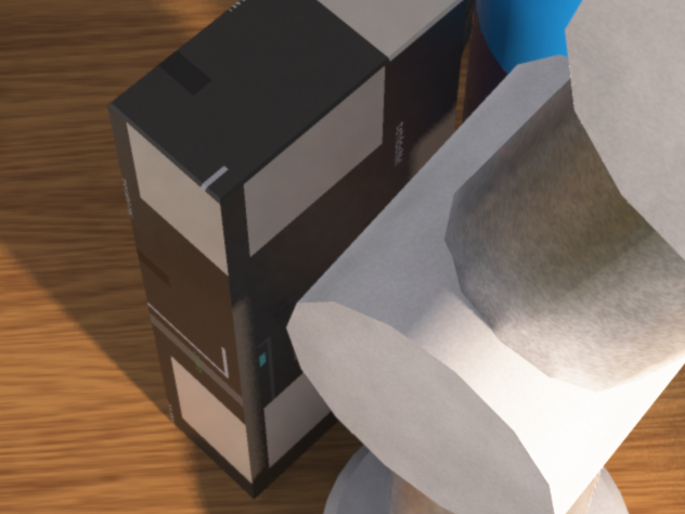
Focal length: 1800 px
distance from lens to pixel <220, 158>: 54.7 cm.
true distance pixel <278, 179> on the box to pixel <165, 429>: 23.7 cm
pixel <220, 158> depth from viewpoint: 54.7 cm
